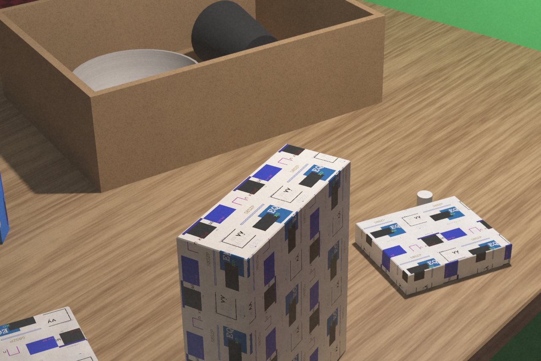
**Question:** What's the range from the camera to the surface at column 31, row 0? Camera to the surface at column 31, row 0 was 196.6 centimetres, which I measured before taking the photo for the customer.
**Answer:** No need to estimate: it's 196.6 centimetres.

